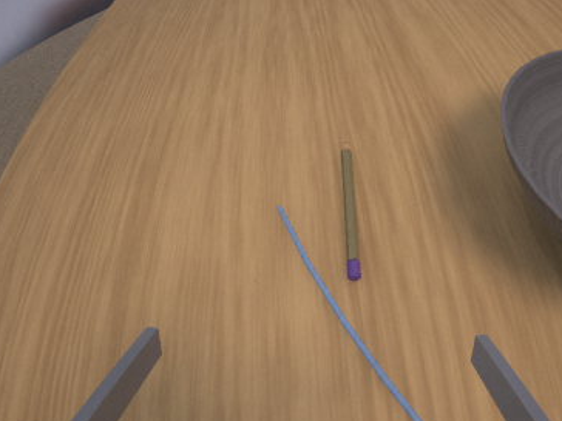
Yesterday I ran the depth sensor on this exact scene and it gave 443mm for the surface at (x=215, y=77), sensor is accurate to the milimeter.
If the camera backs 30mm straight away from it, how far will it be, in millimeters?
473

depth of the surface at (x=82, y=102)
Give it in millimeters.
523

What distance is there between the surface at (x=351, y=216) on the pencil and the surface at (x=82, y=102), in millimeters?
437

